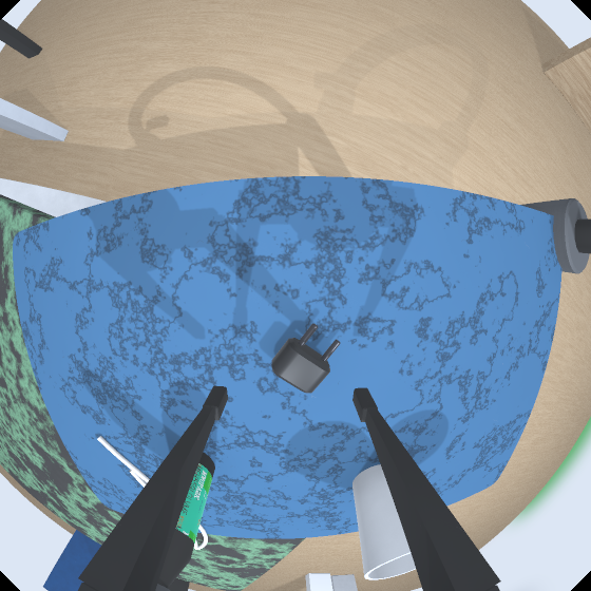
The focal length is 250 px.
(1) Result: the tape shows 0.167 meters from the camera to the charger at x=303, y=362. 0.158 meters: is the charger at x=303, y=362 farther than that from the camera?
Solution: yes
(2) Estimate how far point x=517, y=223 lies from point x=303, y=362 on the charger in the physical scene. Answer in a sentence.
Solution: The direct distance between point x=303, y=362 on the charger and point x=517, y=223 works out to 0.258 meters.
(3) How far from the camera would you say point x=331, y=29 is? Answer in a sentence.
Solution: The distance from the camera to point x=331, y=29 is 0.782 meters.
